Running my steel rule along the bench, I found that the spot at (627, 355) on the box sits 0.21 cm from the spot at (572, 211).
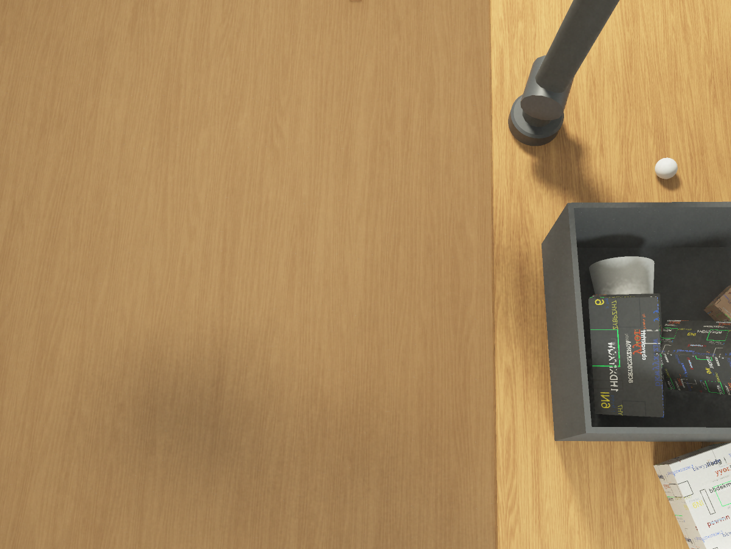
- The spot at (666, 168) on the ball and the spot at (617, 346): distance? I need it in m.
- about 0.325 m
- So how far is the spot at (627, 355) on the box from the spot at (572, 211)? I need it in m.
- It looks closer to 0.208 m, so I'd double-check that 0.21 cm.
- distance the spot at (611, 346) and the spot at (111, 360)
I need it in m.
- about 1.394 m
